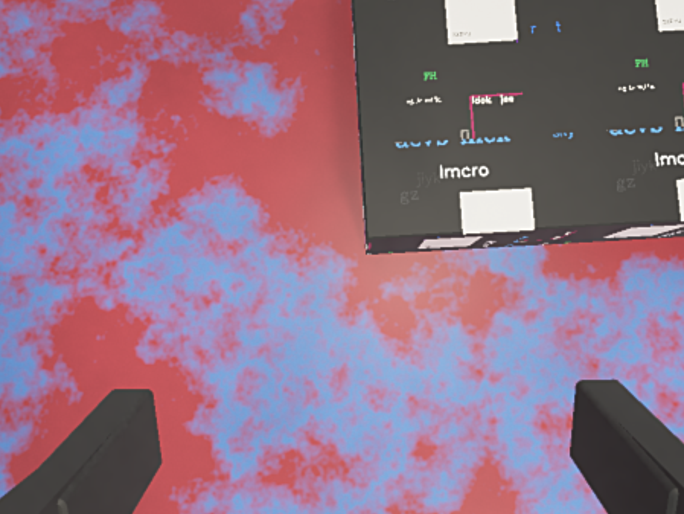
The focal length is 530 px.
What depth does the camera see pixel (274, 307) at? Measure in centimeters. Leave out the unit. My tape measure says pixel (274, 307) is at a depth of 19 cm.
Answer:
19
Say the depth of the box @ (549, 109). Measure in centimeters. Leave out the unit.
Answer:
15.5
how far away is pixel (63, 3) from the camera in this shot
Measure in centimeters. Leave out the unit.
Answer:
20.7
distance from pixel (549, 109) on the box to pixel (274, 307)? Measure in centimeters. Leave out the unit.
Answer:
11
